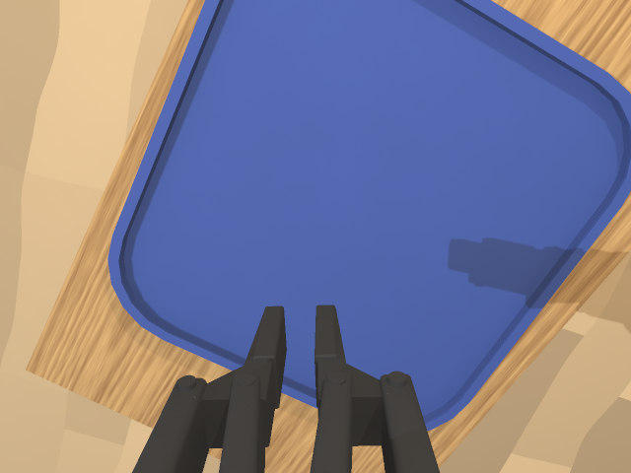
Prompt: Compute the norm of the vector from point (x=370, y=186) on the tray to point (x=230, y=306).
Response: 118 mm

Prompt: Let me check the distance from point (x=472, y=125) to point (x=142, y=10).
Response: 189 mm

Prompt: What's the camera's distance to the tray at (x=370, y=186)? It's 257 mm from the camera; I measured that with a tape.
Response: 257 mm

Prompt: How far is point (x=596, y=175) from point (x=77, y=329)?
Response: 331 mm

